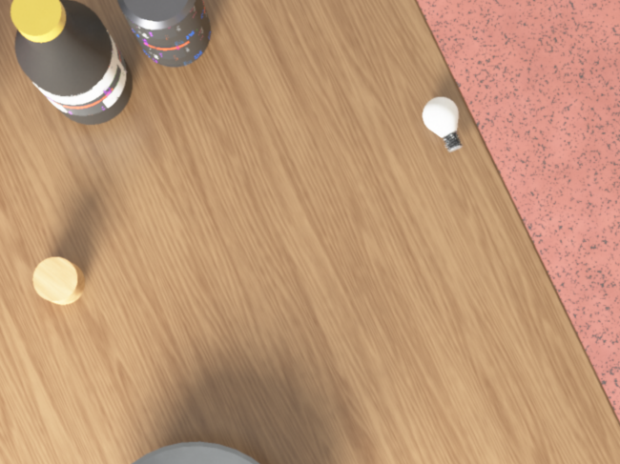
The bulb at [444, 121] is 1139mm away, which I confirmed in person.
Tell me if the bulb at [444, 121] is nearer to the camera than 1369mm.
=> yep
